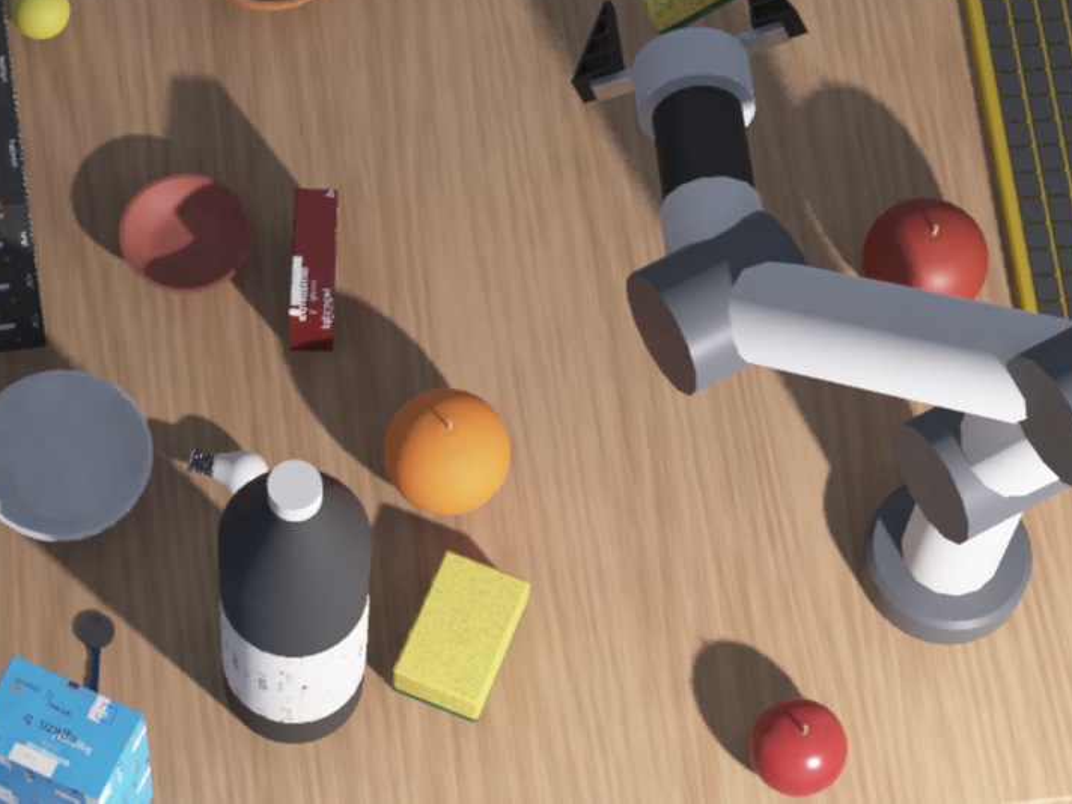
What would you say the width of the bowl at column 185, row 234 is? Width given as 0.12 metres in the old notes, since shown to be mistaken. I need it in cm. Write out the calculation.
Depth: about 245.4 cm
Edges: (119, 233), (252, 233)
Size in pixels = 252 - 119 = 133 px
Focal length: about 3730 px
Actual size = depth * size in pixels / focal length = 245.4 * 133 / 3730 = 8.8 cm
